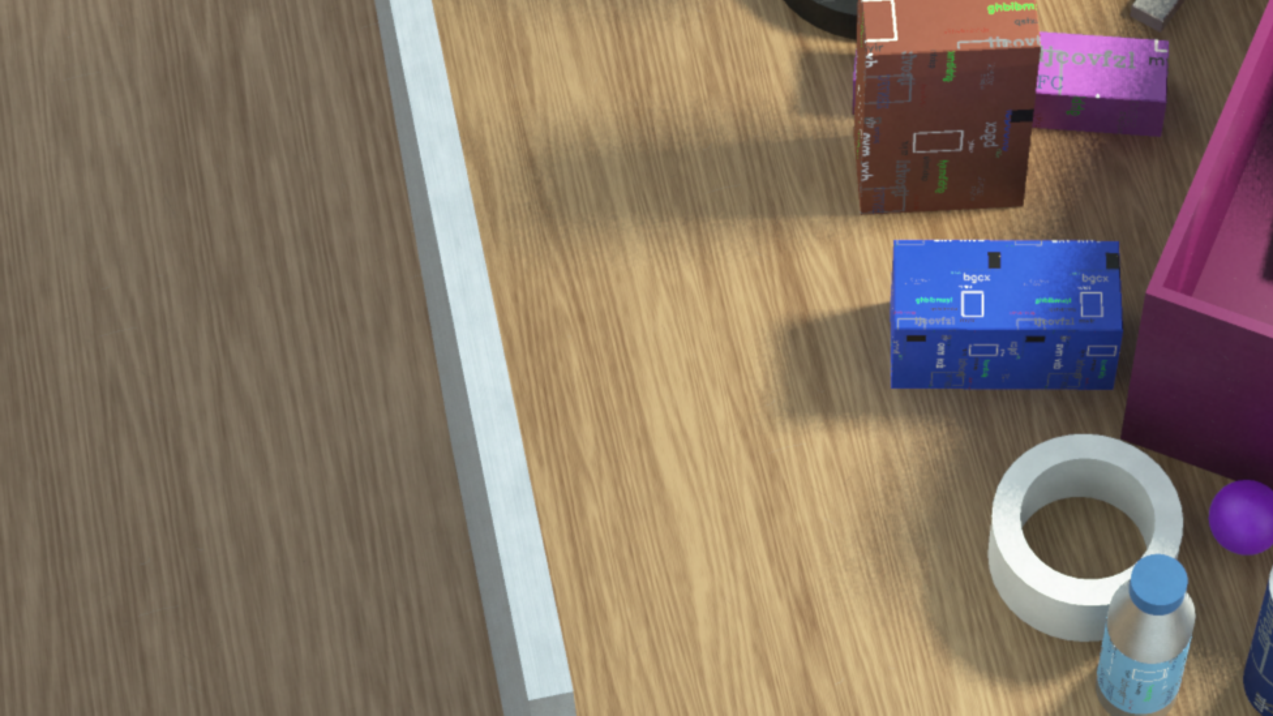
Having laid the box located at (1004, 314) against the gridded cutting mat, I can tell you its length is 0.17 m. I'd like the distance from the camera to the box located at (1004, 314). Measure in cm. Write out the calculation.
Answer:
Physical span = 17.0 cm (from the question)
Opposite edges: (891, 314), (1122, 314)
Span in pixels = 1122 - 891 = 231 px
Focal length ~ 3560 px
Distance = focal length * physical span / span in pixels = 3560 * 17.0 / 231 = 262.0 cm
